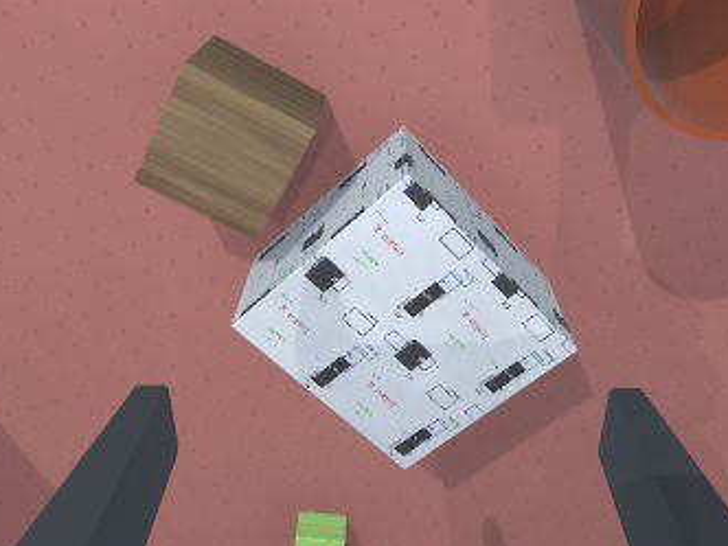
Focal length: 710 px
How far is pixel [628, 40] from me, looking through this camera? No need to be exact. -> 0.21m.
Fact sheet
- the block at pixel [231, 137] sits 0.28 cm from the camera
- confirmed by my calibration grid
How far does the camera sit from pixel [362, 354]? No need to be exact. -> 0.32m.
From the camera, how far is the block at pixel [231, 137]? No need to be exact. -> It looks closer to 0.28m, so I'd double-check that 0.28 cm.
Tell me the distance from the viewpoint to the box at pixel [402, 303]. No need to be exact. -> 0.3m.
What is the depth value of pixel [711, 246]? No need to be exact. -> 0.36m.
